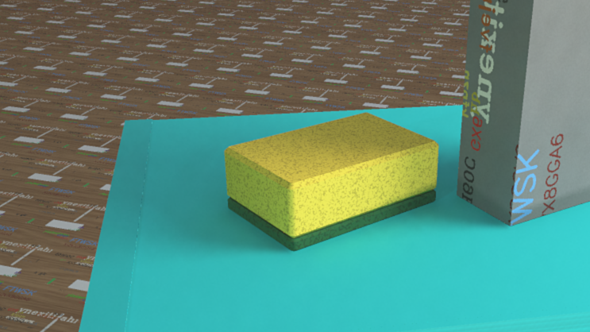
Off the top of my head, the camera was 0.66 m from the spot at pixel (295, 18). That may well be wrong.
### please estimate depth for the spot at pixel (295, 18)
About 2.915 m

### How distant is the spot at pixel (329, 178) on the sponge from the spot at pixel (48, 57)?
About 2.254 m

